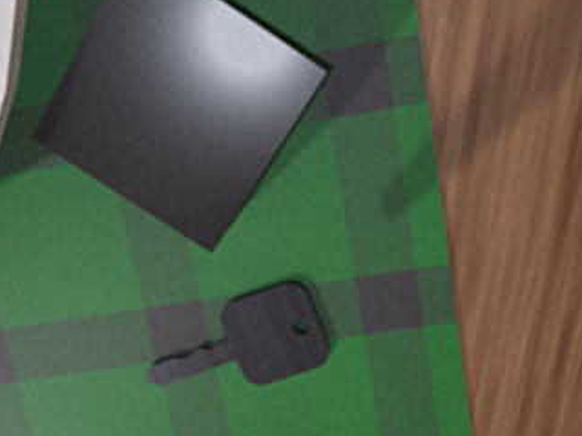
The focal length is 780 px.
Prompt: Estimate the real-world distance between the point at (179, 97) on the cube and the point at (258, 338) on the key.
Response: 69 mm

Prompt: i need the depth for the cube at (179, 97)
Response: 137 mm

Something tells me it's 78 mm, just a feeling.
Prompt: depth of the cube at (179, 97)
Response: 137 mm

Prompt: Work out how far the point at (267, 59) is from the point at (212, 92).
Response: 11 mm

